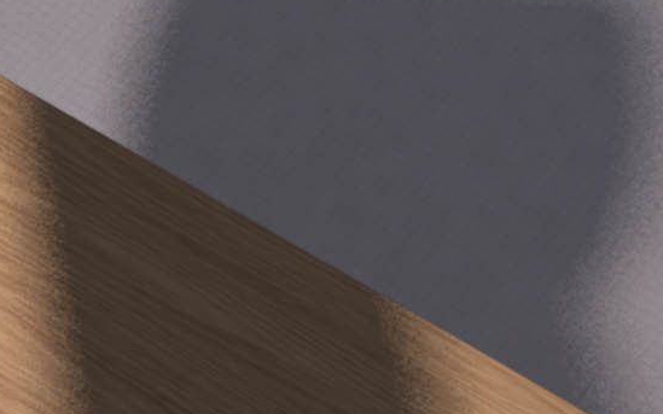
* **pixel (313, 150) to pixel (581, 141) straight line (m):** 0.23
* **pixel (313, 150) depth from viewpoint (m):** 2.35
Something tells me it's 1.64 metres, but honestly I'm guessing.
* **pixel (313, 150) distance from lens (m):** 2.35
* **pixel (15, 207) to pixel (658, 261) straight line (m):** 0.9
